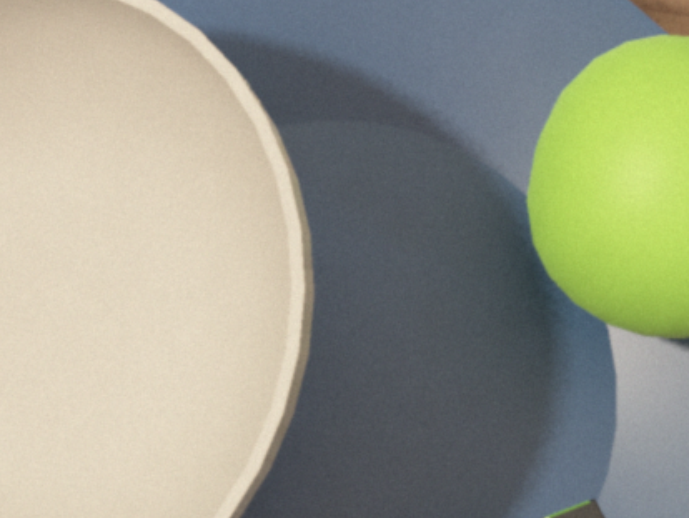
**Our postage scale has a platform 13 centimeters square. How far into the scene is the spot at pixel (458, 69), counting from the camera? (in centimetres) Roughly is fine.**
The z-distance from the camera to the spot at pixel (458, 69) is 71 centimeters.

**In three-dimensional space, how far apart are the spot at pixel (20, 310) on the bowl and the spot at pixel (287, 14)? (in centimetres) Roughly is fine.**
The direct distance between the spot at pixel (20, 310) on the bowl and the spot at pixel (287, 14) works out to 10 centimeters.

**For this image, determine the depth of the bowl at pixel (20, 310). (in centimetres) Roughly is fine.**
Seen from the camera, the bowl at pixel (20, 310) lies at a depth of 67 centimeters.

